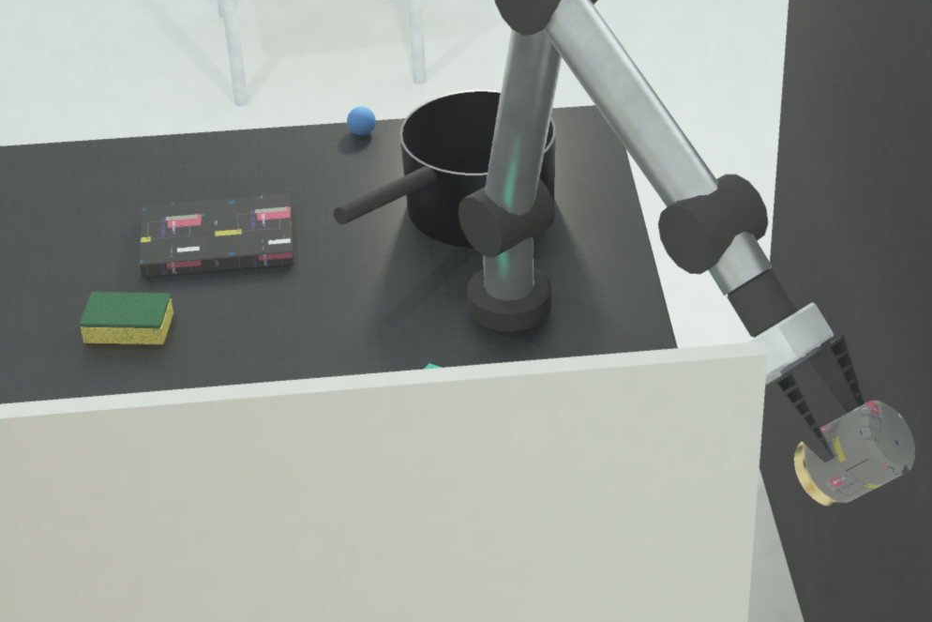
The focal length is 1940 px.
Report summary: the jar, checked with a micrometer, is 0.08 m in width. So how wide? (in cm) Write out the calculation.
True span ≈ 8.0 cm, as given
No estimate is needed, so the answer is 8.0 cm.
